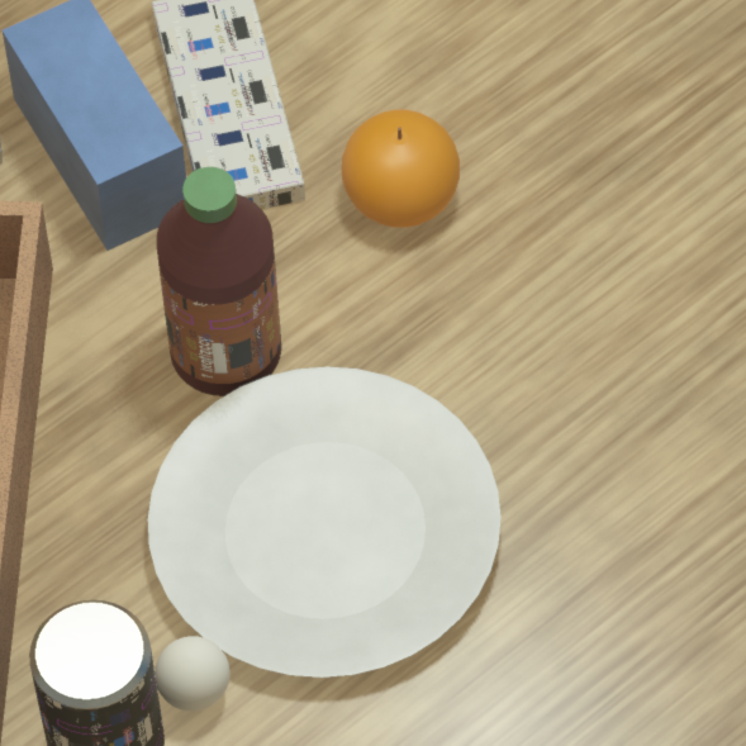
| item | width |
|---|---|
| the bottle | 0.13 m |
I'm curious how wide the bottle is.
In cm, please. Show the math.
Real size ~ 13.0 cm (given)
So the width is 13.0 cm.
